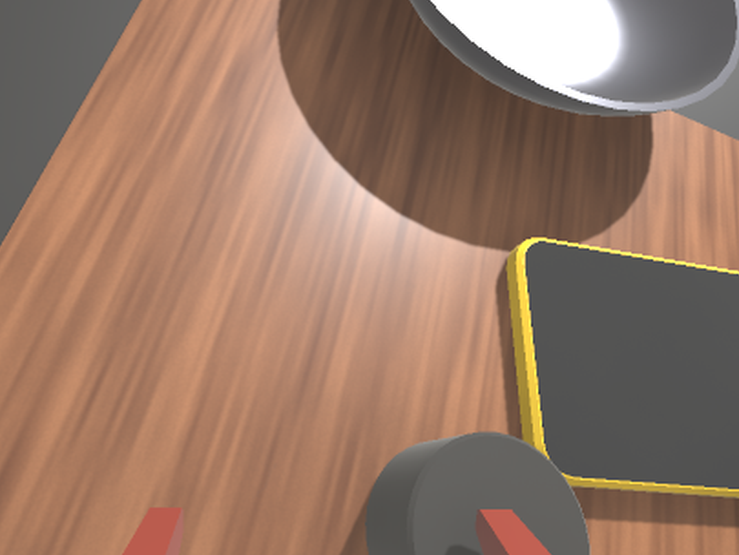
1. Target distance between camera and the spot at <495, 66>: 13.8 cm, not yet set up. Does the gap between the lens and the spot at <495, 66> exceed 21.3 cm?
No.
